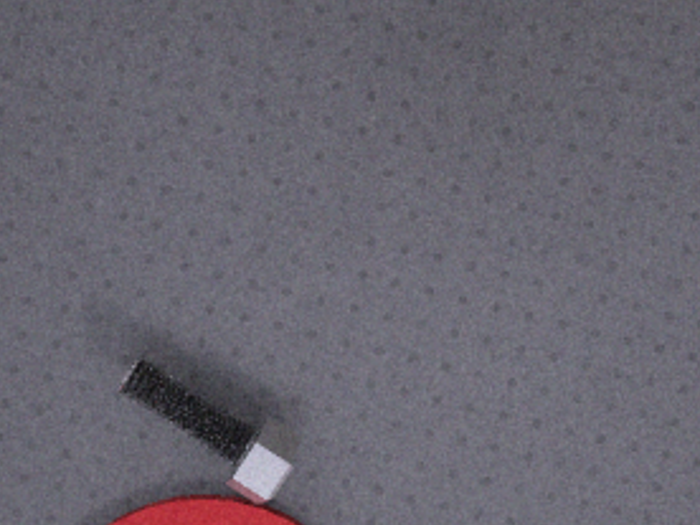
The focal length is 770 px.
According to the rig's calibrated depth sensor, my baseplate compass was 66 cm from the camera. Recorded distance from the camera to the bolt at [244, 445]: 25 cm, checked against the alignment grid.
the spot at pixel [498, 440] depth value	27.4 cm
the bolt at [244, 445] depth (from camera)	25 cm
